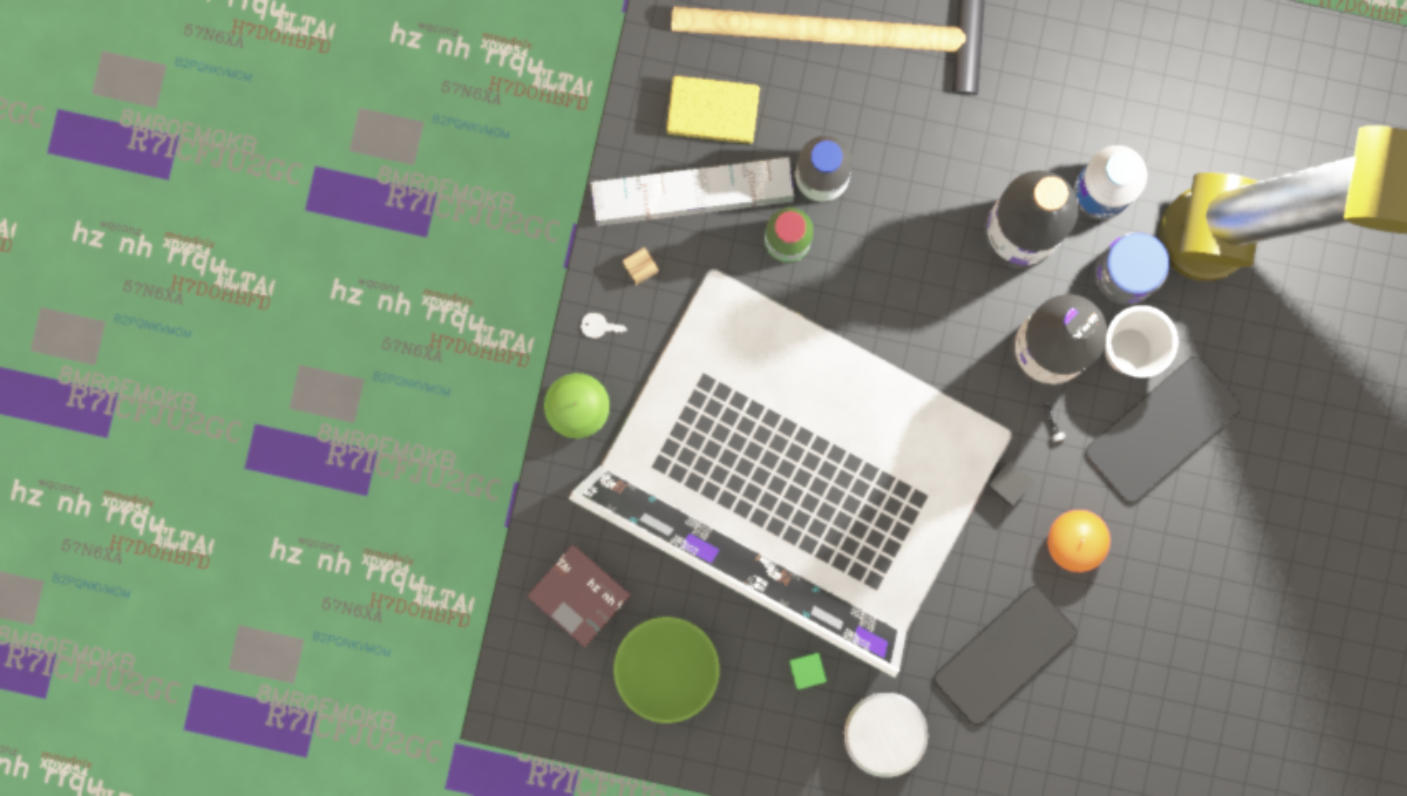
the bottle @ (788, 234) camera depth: 3.27 m
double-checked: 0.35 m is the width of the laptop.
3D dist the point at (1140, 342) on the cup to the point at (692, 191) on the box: 0.48 m
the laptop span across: 0.35 m
